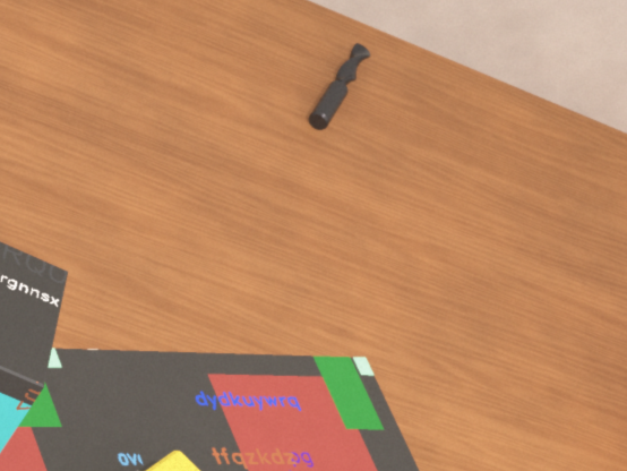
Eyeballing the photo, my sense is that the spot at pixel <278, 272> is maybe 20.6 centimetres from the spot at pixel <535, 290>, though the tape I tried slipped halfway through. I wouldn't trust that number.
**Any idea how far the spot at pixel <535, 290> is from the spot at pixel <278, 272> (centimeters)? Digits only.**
17.6

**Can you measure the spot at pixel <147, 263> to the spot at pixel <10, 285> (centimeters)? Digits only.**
31.1

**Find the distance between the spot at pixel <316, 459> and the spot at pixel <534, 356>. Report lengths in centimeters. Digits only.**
19.1

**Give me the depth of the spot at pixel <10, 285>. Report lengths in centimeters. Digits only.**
88.6

